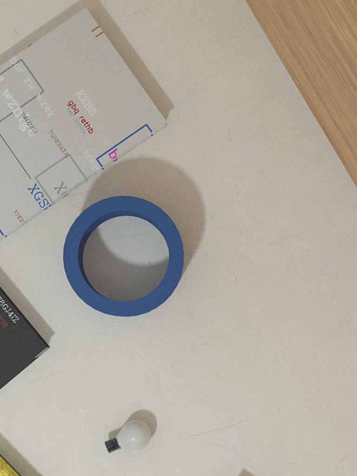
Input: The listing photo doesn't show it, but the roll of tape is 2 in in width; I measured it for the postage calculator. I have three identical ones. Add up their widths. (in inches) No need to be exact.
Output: 6
